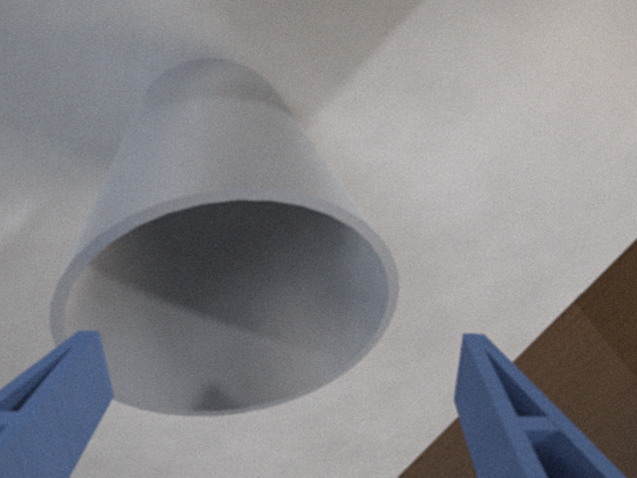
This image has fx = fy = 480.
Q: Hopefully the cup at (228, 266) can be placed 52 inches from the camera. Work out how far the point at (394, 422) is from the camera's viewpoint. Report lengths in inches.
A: About 16.4 inches.
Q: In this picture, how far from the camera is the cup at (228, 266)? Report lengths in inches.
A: About 7.5 inches.
